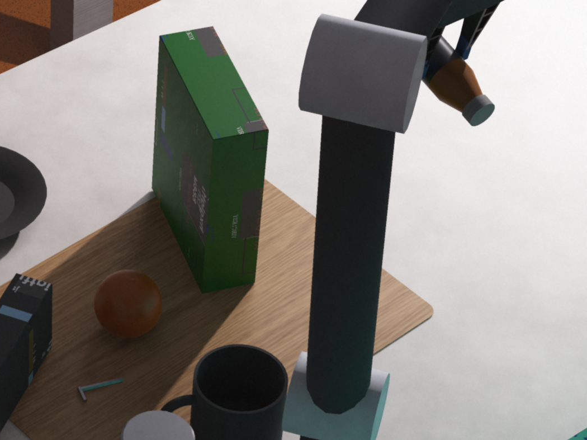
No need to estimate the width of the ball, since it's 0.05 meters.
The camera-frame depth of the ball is 1.79 meters.
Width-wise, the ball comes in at 0.05 meters.
